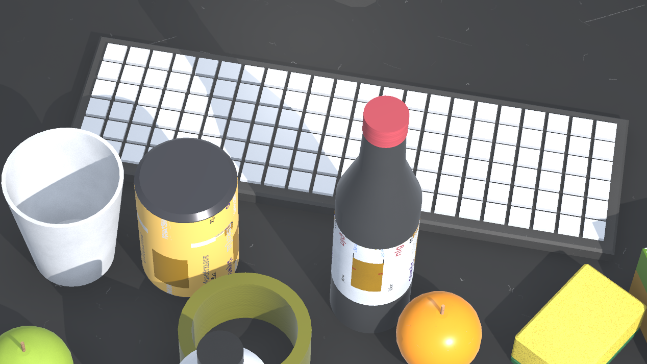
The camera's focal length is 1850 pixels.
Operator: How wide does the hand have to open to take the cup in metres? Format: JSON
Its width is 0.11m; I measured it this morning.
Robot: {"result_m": 0.11}
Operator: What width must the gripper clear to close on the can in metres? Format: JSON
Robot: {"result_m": 0.1}
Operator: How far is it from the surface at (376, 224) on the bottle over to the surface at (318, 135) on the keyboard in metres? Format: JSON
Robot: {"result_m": 0.29}
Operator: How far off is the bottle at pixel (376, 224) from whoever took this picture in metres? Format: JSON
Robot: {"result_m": 1.69}
